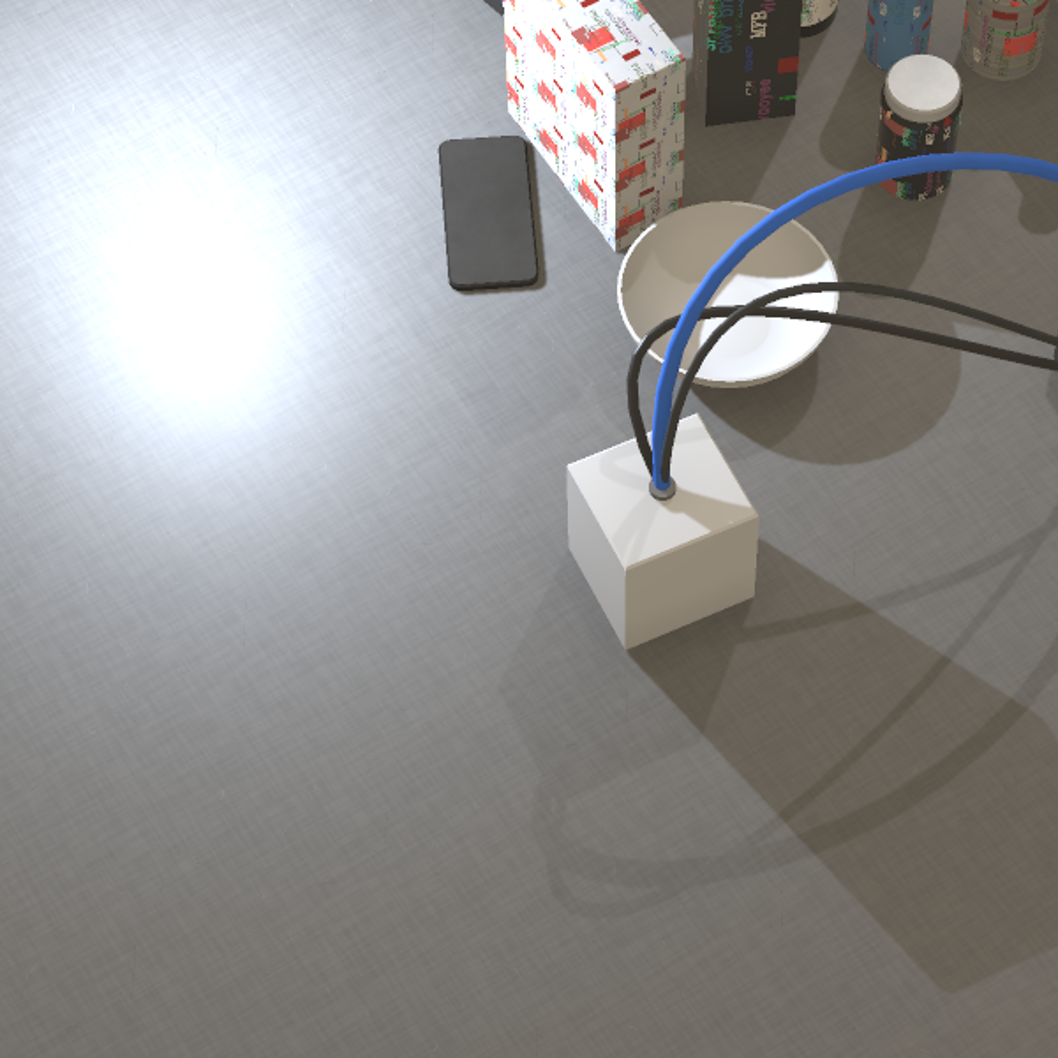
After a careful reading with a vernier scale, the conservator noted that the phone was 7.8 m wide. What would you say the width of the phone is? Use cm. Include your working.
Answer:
7.8 m can't be right, so I'll go by the picture.
Depth ≈ 278.5 cm
Edges: (445, 216), (531, 209)
Size in pixels = √((531 - 445)² + (216 - 209)²) = 86 px
Focal length ≈ 3480 px
Real size = depth · size in pixels / focal length = 278.5 · 86 / 3480 = 6.9 cm
